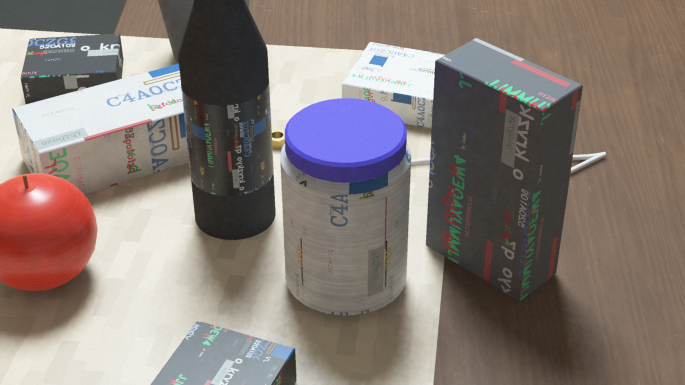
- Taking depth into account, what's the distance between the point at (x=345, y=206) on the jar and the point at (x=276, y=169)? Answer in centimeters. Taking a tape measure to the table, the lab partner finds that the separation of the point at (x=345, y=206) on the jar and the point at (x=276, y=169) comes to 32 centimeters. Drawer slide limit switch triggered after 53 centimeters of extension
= 32
